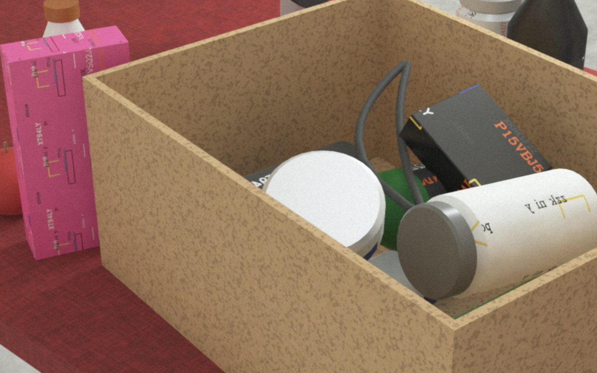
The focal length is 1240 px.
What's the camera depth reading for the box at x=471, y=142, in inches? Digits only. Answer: 35.4
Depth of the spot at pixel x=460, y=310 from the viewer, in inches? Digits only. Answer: 37.5
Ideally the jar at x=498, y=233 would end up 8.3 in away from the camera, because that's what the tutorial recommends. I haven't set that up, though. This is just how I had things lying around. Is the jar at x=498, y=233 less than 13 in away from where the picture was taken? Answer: No
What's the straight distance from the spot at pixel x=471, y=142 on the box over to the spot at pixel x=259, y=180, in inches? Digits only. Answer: 7.2
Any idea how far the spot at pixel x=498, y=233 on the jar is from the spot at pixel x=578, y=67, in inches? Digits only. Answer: 13.9
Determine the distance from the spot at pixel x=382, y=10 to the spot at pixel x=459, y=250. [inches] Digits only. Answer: 15.3
